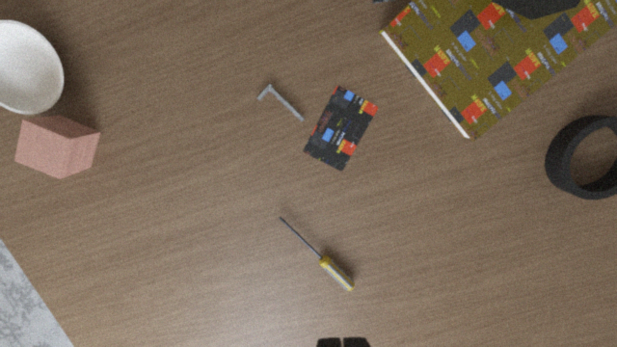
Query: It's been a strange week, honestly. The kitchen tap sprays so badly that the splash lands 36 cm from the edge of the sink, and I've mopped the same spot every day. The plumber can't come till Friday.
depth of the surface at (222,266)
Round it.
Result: 40 cm
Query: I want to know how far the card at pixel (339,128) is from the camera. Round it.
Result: 35 cm
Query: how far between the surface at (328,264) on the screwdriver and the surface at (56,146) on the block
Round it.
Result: 33 cm
